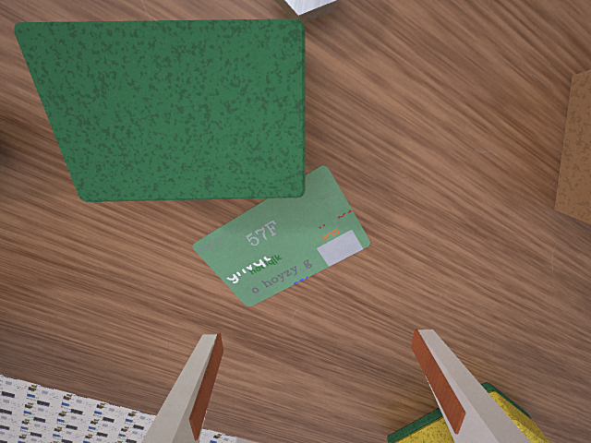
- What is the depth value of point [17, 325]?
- It's 6.5 inches away.
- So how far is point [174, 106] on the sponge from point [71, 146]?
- 1.5 inches or so.
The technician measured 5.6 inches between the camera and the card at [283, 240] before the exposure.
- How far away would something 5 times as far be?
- Going by the figure you gave, it's 28 inches.
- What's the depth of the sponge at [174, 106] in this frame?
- 3.3 inches.
